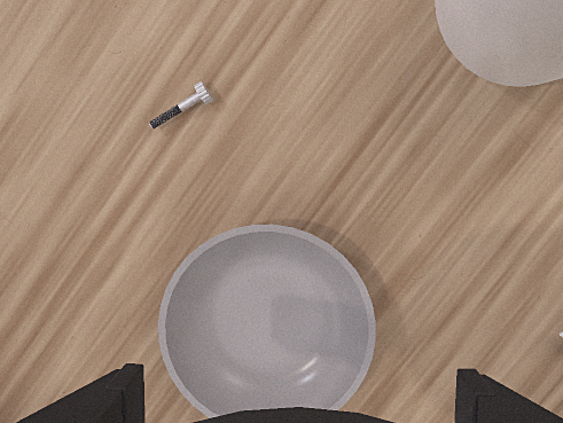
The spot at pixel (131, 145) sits 0.24 m from the camera.
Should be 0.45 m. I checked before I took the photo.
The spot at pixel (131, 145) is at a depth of 0.45 m.
